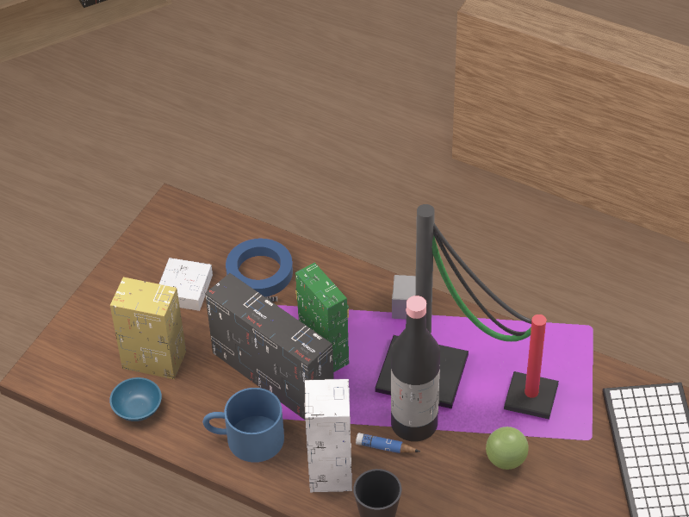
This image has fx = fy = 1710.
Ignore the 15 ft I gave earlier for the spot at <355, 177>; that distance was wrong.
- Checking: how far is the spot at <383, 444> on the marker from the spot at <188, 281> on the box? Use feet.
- 1.5 ft.
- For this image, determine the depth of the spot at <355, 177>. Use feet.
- 14.2 ft.
